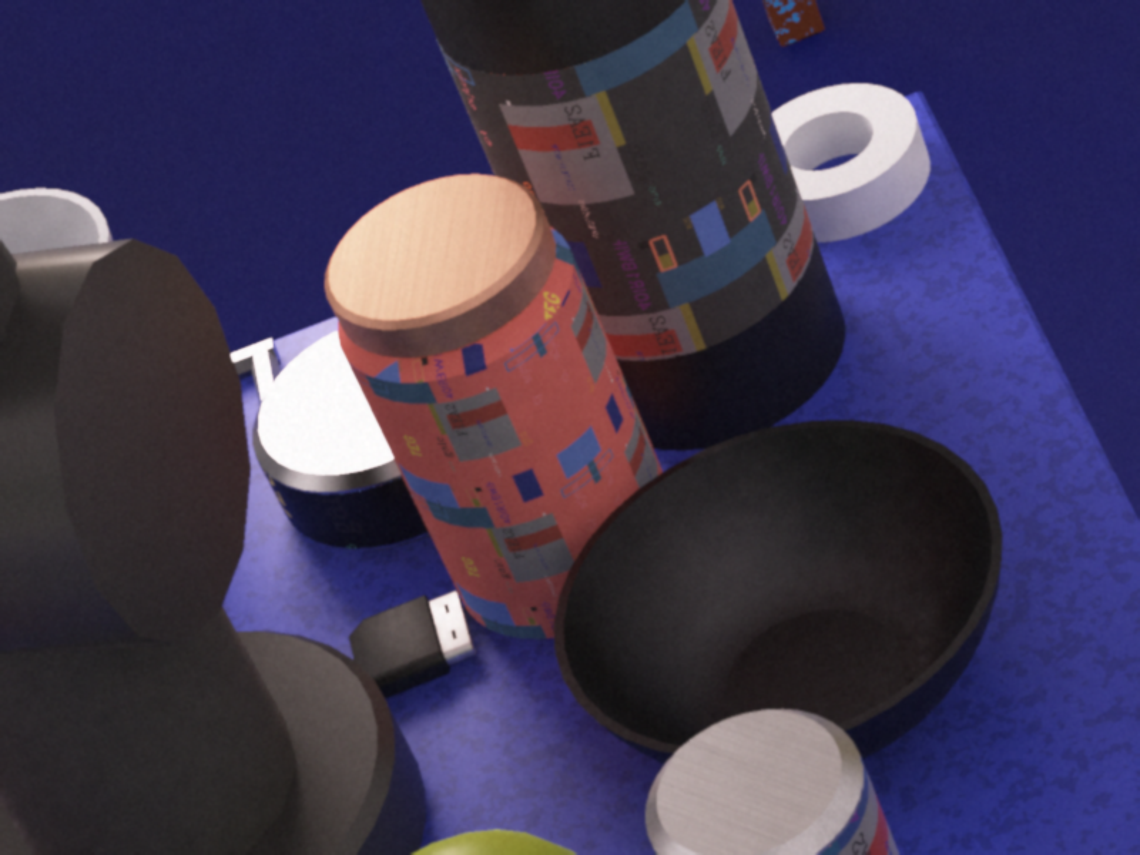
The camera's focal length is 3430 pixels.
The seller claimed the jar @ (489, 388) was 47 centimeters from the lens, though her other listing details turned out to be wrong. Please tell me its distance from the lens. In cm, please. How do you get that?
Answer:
True span: about 12.0 cm
Endpoints: (403, 191), (578, 553)
Span in the image = sqrt((578 - 403)^2 + (553 - 191)^2) = 402 px
Distance from the camera = focal length * true span / span in the image = 3430 * 12.0 / 402 = 102.4 cm
